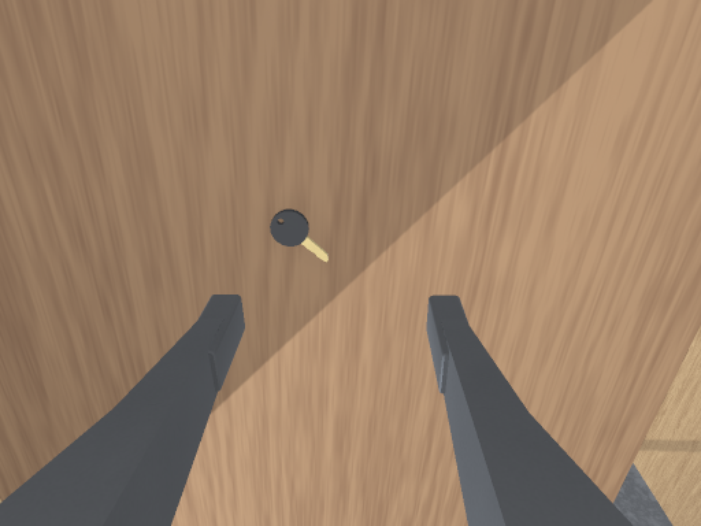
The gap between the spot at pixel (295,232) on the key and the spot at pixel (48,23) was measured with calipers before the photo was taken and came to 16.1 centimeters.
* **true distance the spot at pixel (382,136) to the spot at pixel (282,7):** 8 centimeters
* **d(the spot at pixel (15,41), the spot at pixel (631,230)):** 35.6 centimeters
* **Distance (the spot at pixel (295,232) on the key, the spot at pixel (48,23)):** 16.1 centimeters
